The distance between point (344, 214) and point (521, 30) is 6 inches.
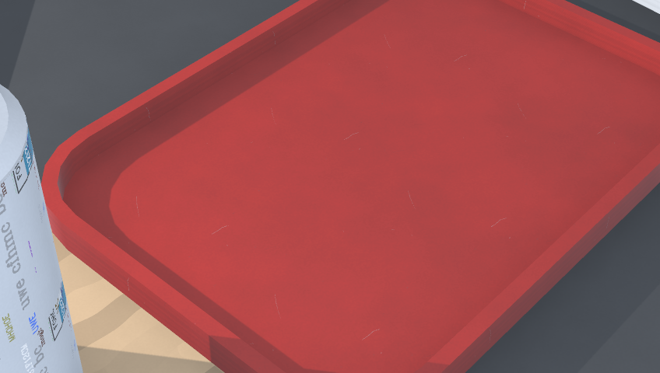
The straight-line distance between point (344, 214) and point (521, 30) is 6 inches.
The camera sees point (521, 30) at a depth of 21 inches.
